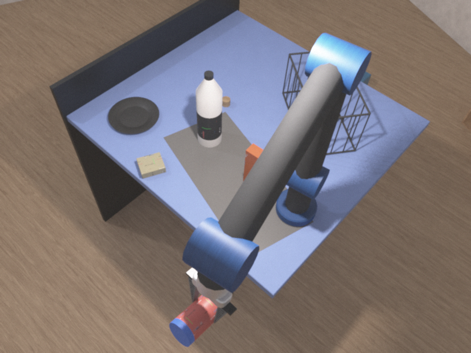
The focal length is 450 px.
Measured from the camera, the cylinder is 1722 millimetres away.
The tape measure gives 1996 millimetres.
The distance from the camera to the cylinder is 1996 millimetres.
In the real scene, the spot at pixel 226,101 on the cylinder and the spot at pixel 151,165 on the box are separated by 467 millimetres, point to point.
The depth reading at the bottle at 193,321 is 1123 millimetres.
